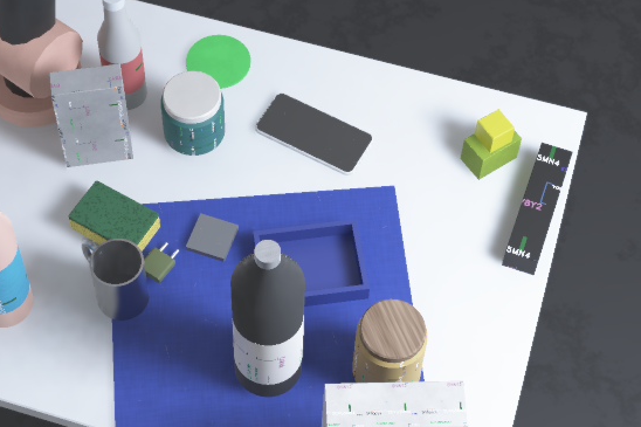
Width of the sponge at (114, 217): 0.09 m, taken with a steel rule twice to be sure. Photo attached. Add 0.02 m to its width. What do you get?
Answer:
0.11 m.
